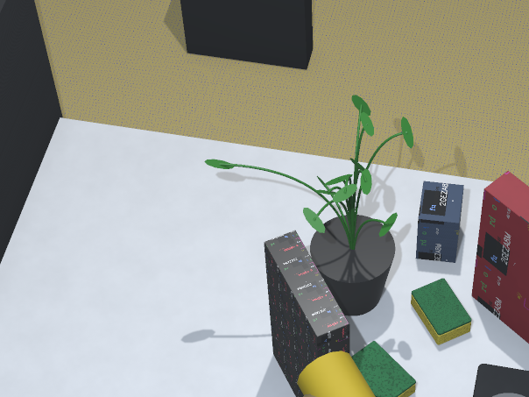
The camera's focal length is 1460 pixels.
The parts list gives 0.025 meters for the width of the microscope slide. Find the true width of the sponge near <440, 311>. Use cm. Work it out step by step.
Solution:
Distance ≈ 249.2 cm
Edge pixels: (423, 322), (458, 299)
Size in the image = √((458 - 423)² + (322 - 299)²) = 42 px
Actual size = distance × size in the image / focal length = 249.2 × 42 / 1460 = 7.2 cm
